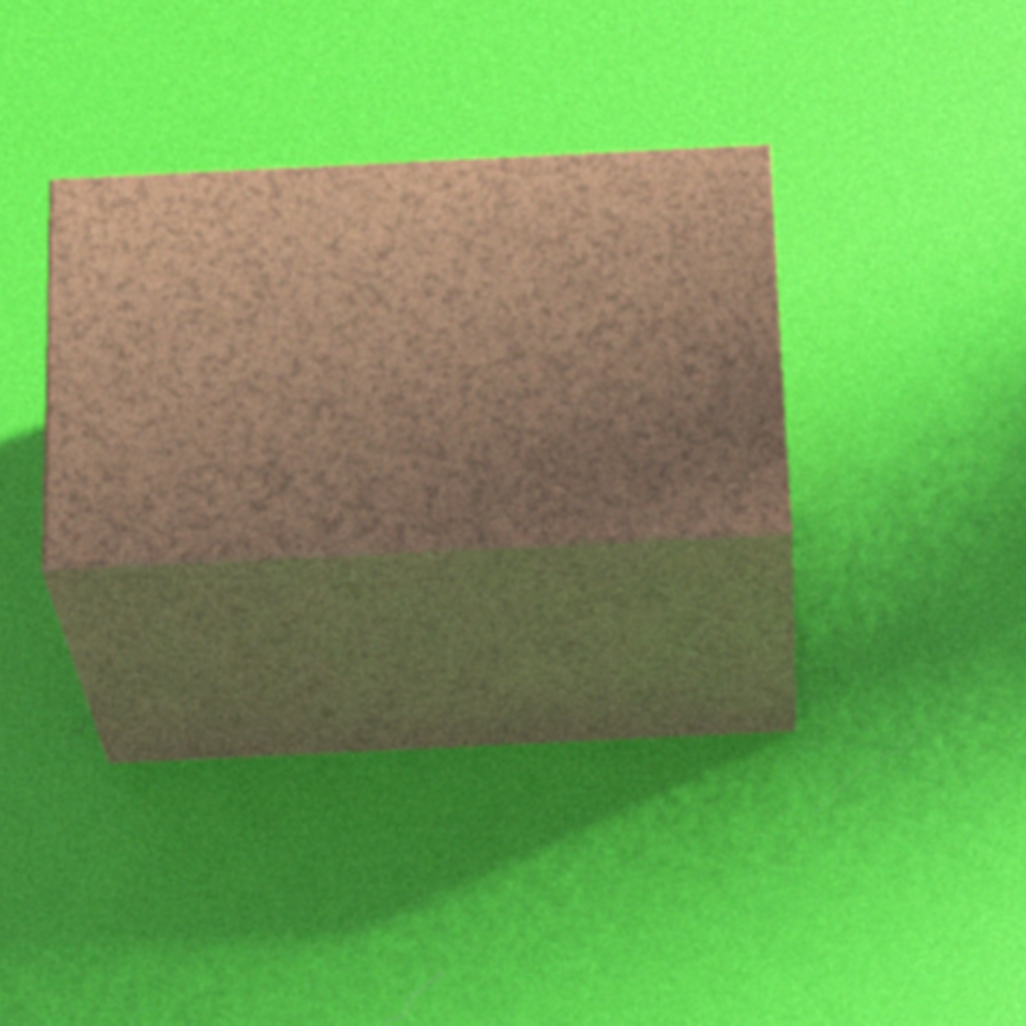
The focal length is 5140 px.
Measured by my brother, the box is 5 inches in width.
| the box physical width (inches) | 5 |
